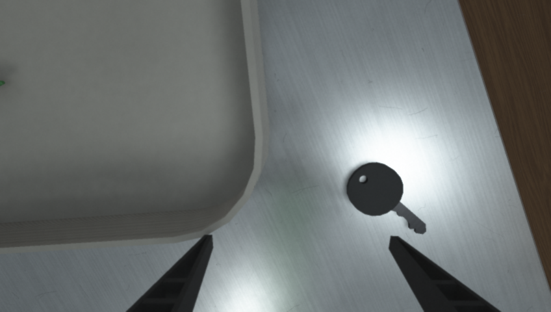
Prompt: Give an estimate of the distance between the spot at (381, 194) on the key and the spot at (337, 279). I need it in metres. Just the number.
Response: 0.052

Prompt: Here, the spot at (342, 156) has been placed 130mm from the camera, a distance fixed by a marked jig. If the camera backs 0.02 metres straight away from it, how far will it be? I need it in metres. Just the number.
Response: 0.15

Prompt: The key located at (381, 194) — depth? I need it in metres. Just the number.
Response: 0.129

